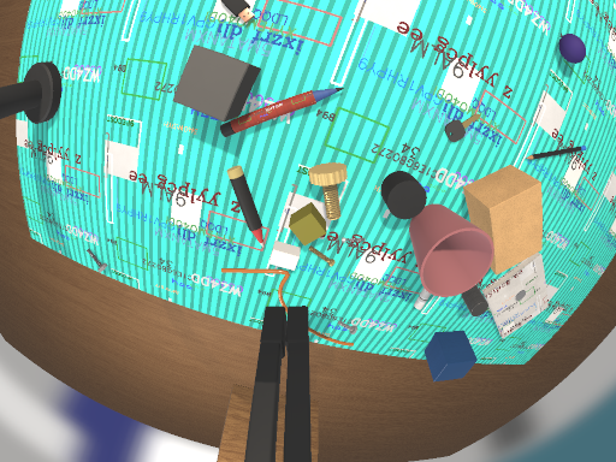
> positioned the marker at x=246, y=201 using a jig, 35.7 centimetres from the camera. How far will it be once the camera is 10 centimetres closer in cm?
25.7 centimetres
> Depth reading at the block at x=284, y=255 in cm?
39.1 centimetres
